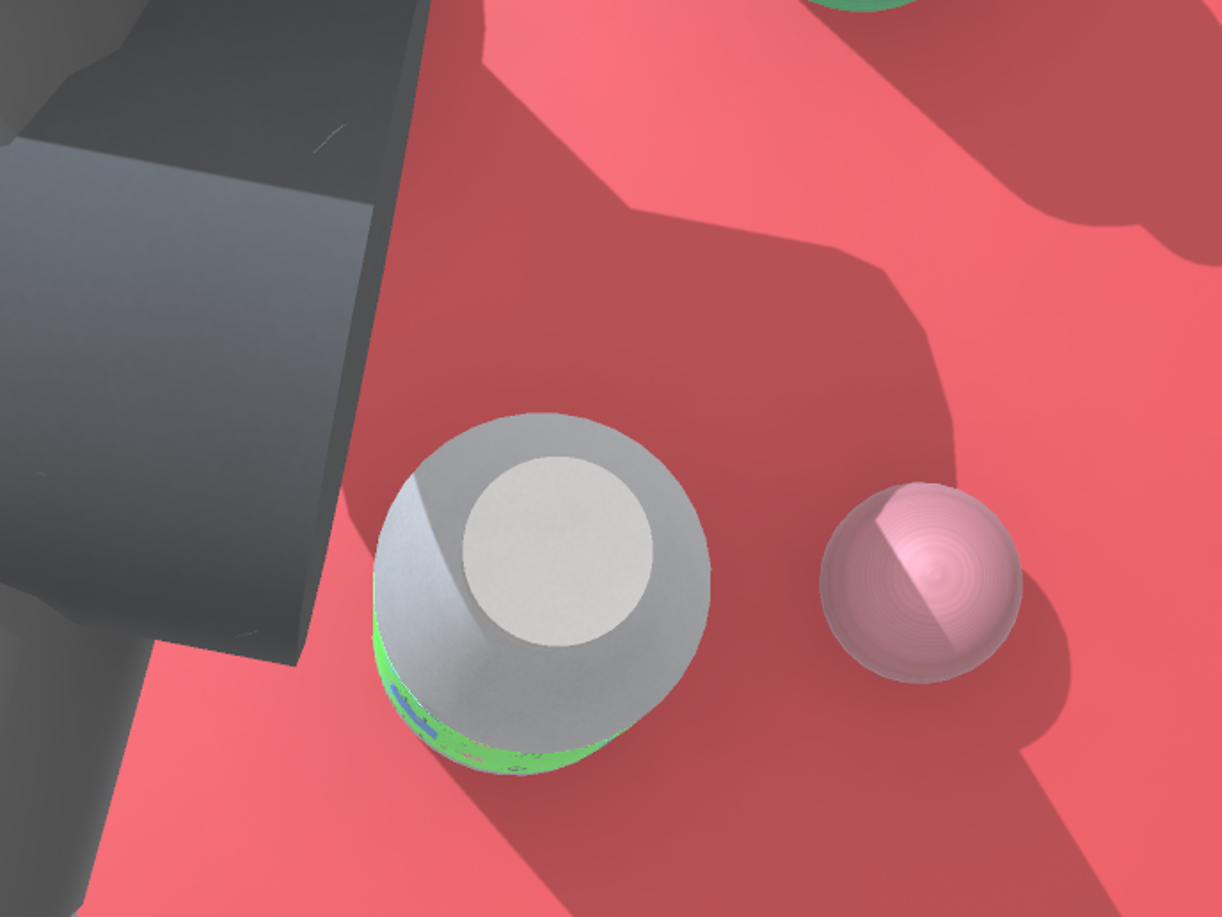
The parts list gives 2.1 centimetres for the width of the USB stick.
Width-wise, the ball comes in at 3.9 centimetres.
